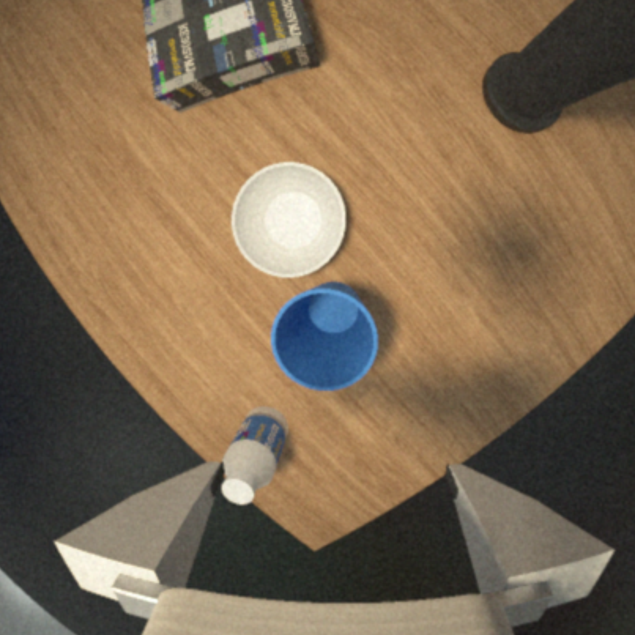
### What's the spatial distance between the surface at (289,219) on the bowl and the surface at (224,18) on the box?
21.6 centimeters

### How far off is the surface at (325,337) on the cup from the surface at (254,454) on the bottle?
13.5 centimeters

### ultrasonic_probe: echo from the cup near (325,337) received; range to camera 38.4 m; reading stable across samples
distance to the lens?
About 38.4 centimeters, going by the photo. Is 38.4 m a typo?

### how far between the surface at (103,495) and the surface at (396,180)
214 centimeters

